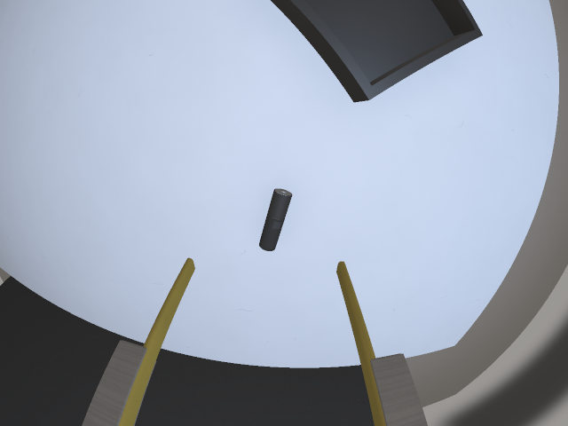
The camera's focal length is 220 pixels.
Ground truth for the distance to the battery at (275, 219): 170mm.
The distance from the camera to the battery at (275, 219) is 170mm.
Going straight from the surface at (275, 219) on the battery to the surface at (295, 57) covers 122mm.
